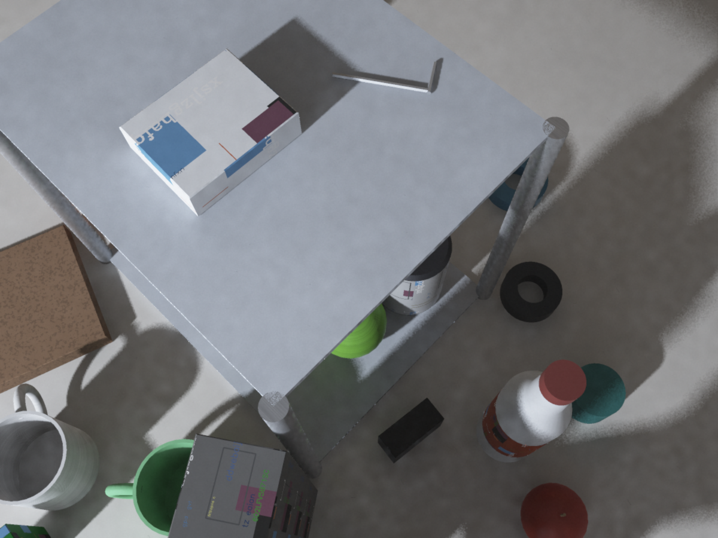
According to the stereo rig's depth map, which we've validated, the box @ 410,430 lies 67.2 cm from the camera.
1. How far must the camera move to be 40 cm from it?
27.2 cm.
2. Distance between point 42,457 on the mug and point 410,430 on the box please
37.1 cm.
